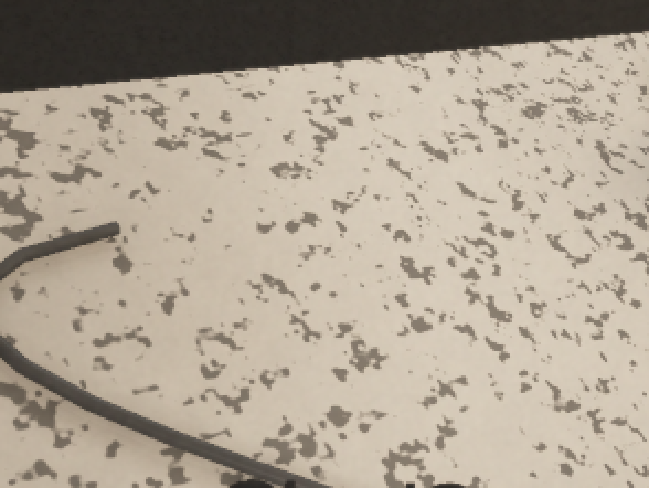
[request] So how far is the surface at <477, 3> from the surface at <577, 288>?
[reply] approx. 1481 mm
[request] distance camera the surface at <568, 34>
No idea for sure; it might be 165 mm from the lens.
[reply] approx. 1710 mm
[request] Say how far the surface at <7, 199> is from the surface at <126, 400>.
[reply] approx. 71 mm
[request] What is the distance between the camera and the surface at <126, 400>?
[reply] approx. 228 mm
